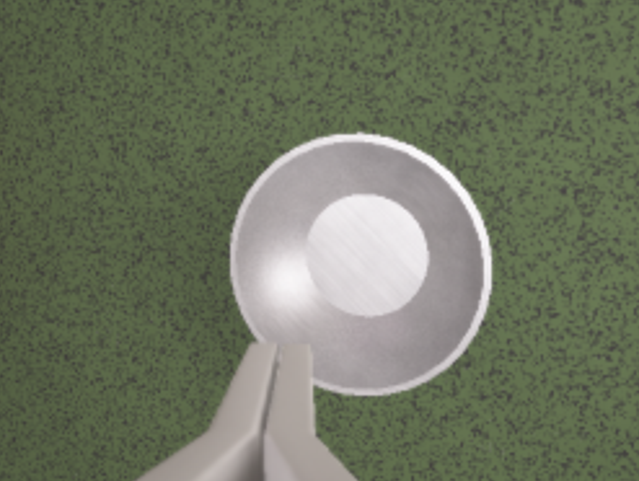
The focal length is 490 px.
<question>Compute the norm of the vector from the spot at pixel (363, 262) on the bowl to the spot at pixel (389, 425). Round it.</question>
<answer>0.09m.</answer>
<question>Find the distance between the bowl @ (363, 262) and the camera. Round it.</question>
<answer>0.24m.</answer>
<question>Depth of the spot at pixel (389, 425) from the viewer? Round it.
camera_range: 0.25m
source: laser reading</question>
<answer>0.25m.</answer>
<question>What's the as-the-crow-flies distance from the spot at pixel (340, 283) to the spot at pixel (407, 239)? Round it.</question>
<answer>0.04m.</answer>
